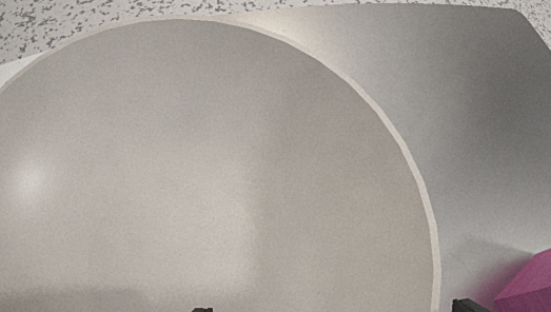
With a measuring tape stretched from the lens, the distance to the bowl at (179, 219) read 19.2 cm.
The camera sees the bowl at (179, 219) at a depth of 19.2 cm.
